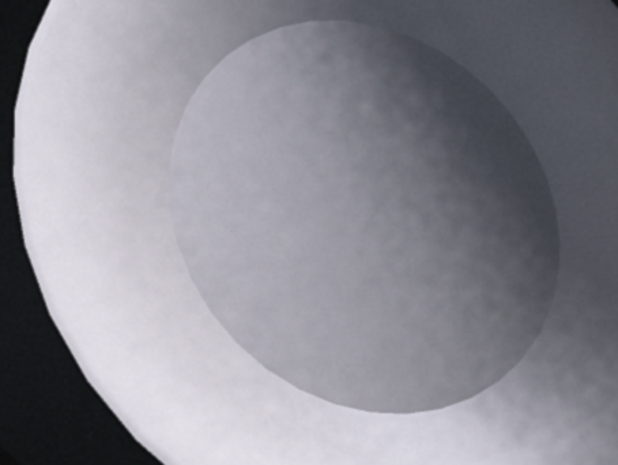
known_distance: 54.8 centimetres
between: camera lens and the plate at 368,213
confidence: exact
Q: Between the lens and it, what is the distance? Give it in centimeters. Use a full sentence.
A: The plate at 368,213 has a depth from the camera of 54.8 centimetres.
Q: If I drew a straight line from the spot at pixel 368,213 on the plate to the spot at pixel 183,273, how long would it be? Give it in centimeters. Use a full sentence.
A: Measured in 3D, the distance from the spot at pixel 368,213 on the plate to the spot at pixel 183,273 is 7.5 centimetres.
